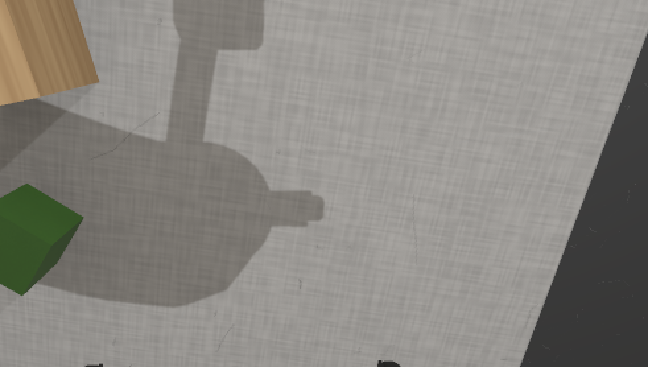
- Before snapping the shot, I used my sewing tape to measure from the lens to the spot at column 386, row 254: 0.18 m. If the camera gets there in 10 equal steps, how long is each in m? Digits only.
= 0.018
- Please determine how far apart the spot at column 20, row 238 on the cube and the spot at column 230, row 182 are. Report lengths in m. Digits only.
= 0.073
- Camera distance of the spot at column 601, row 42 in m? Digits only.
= 0.159
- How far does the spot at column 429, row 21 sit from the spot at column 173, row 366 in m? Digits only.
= 0.17
